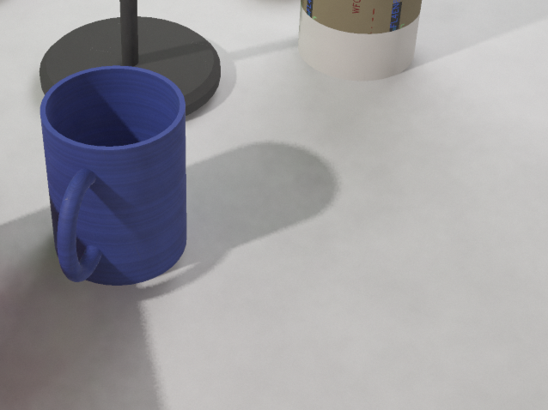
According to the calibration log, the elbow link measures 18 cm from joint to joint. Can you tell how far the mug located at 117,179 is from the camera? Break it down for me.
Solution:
True span ~ 7.7 cm
Endpoints: (47, 176), (186, 174)
Span in pixels = sqrt((186 - 47)**2 + (176 - 174)**2) = 139 px
Focal length ~ 1100 px
Distance from the camera = focal length * true span / span in pixels = 1100 * 7.7 / 139 = 60.9 cm
